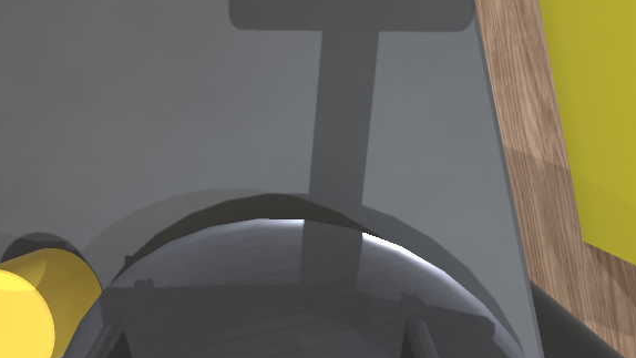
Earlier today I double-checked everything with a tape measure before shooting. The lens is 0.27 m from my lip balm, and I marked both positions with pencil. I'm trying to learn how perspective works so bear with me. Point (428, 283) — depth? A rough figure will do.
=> The depth is 0.12 m.
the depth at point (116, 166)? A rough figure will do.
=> Depth: 0.14 m.
